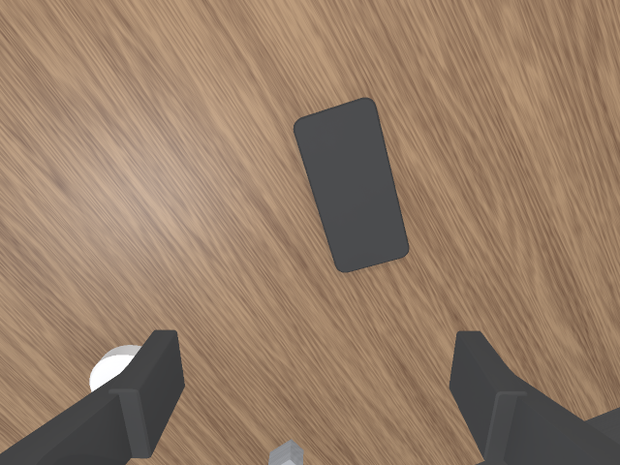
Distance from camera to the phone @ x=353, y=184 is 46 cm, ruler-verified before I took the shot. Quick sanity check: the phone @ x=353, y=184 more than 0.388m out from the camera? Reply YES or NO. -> YES.
